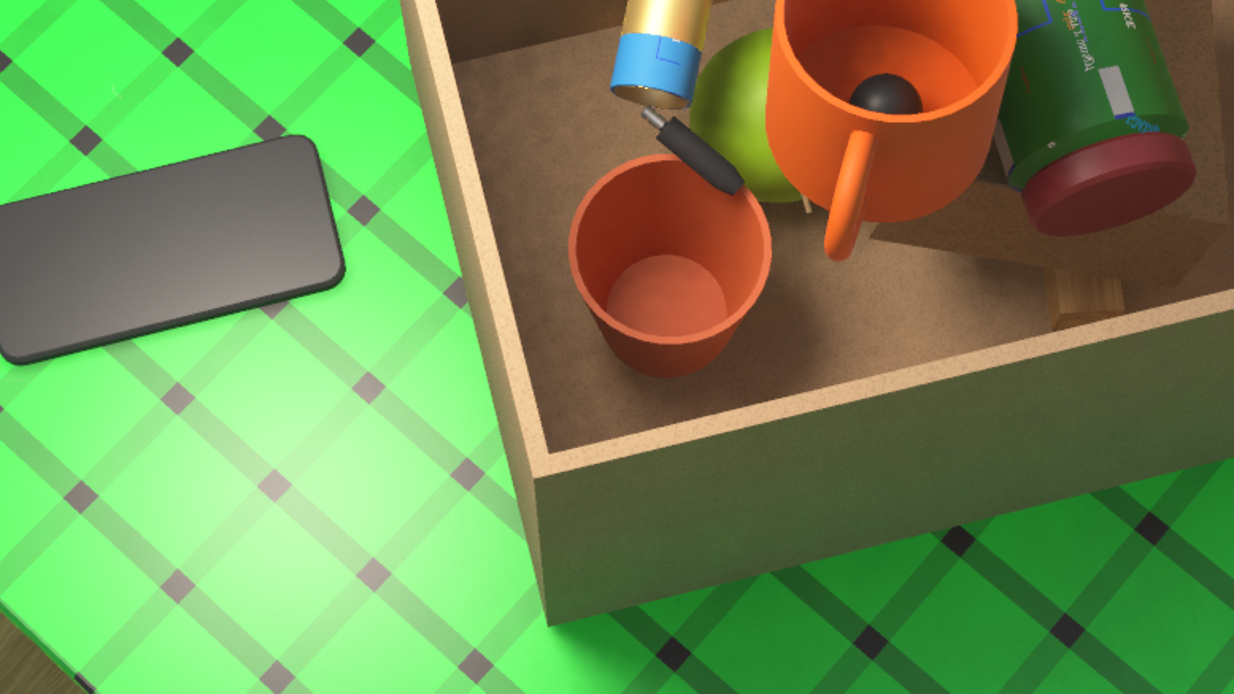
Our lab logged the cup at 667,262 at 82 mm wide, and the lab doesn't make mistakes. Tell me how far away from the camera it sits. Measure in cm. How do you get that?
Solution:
True size: about 8.2 cm (as stated)
Opposite edges: (574, 219), (750, 307)
Apparent size = sqrt((750 - 574)^2 + (307 - 219)^2) = 197 px
Focal length: about 2800 px
Distance from the camera = focal length * true size / apparent size = 2800 * 8.2 / 197 = 116.5 cm
